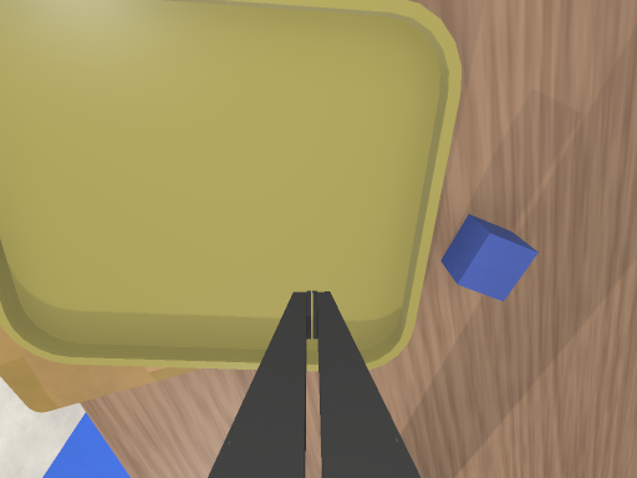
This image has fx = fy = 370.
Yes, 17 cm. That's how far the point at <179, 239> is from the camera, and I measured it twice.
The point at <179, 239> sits 17 cm from the camera.
